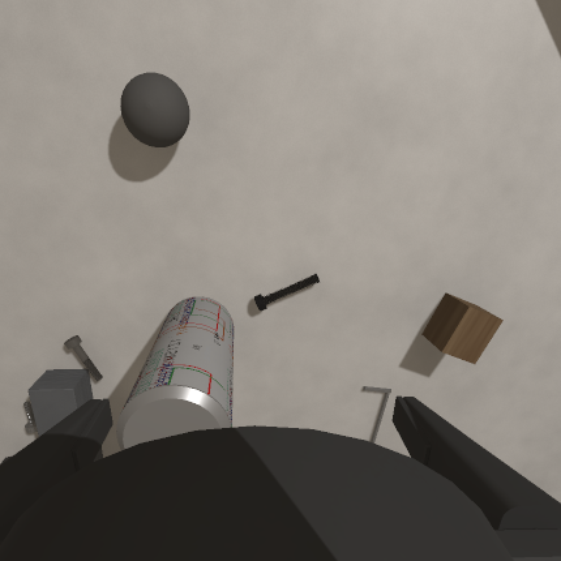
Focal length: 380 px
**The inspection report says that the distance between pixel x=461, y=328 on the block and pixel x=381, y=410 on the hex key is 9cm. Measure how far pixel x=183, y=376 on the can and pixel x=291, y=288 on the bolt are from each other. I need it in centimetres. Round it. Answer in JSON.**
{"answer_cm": 11}

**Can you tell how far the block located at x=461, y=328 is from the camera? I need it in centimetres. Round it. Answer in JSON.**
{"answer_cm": 25}

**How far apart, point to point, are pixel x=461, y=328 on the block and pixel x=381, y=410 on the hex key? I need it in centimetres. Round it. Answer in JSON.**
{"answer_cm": 9}

